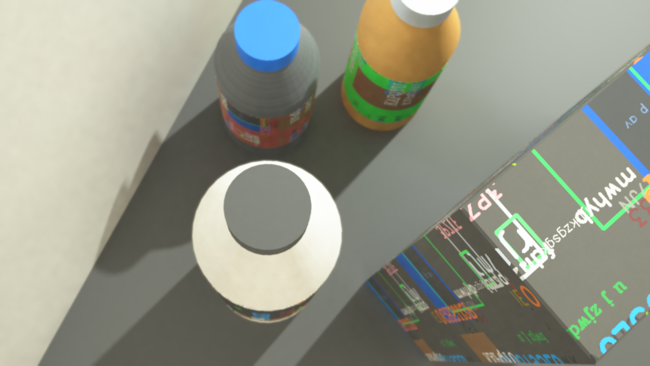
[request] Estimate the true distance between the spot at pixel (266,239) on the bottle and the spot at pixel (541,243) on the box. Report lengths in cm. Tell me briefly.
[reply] It's about 8.8 cm.
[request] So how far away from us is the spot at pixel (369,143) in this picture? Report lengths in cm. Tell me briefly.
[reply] 43.2 cm from the camera.
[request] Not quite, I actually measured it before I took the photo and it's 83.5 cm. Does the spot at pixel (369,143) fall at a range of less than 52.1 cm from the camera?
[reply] No.
